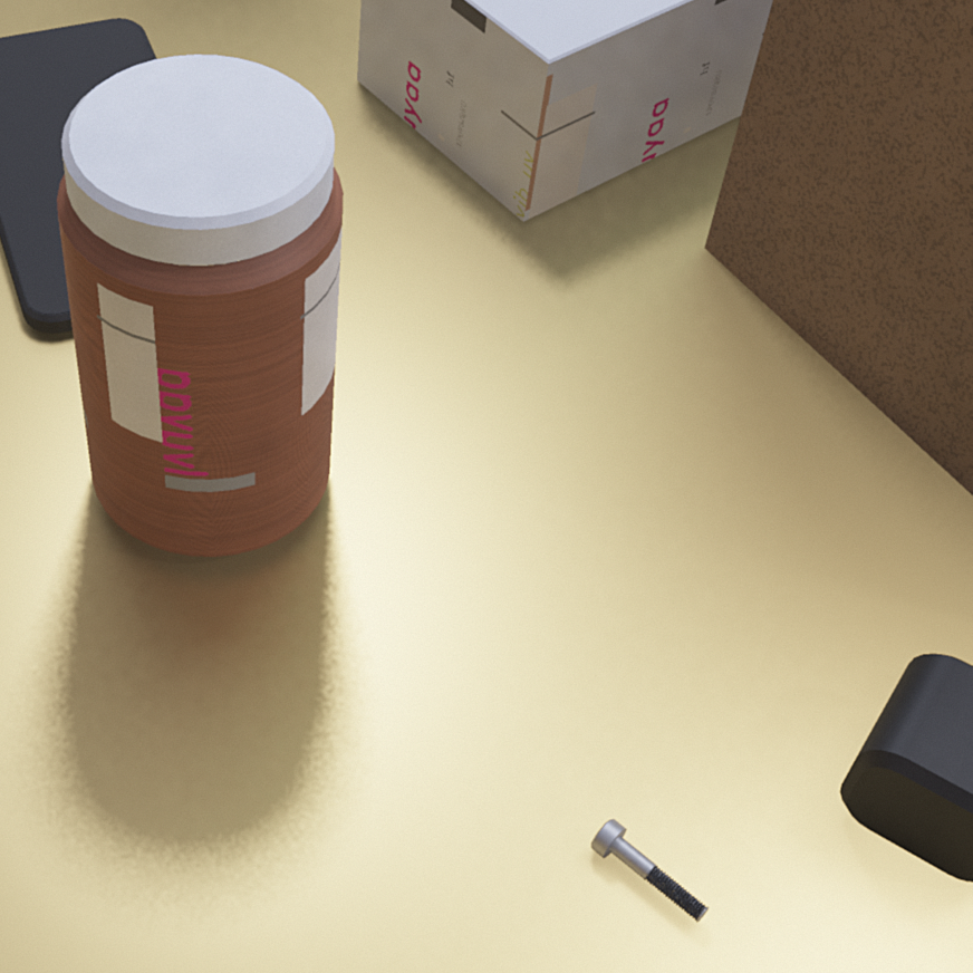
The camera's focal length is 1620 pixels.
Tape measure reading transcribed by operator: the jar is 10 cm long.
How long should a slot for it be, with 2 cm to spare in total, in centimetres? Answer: 12 cm
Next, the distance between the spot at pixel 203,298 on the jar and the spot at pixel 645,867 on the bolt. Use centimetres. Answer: 12.8 cm
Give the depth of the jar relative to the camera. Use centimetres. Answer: 27.8 cm
